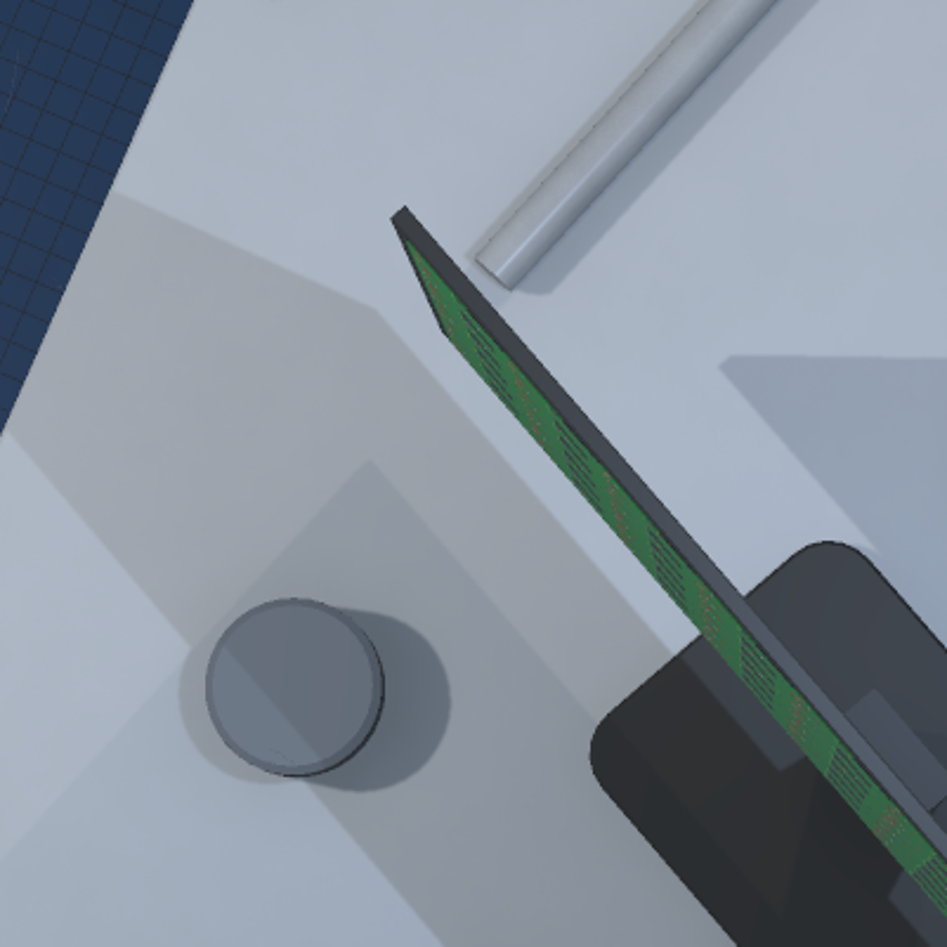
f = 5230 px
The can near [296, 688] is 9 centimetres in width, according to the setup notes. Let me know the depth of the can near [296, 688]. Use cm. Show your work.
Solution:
Actual size = 9.0 cm (given)
Opposite edges: (232, 625), (358, 752)
Size in pixels = √((358 - 232)² + (752 - 625)²) = 179 px
Depth = focal length · actual size / size in pixels = 5230 · 9.0 / 179 = 263.0 cm
